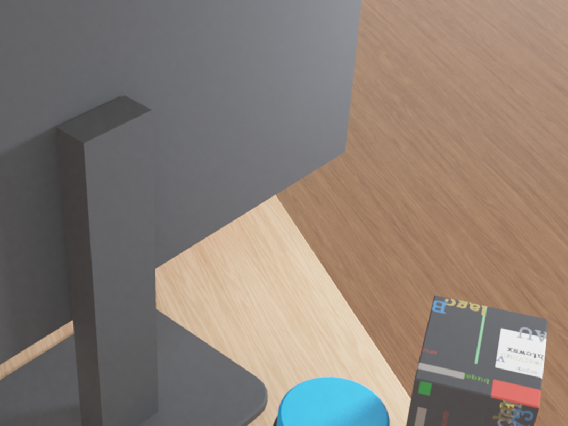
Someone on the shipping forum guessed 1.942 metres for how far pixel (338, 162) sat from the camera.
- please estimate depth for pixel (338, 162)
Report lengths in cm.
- Roughly 270.3 centimeters.
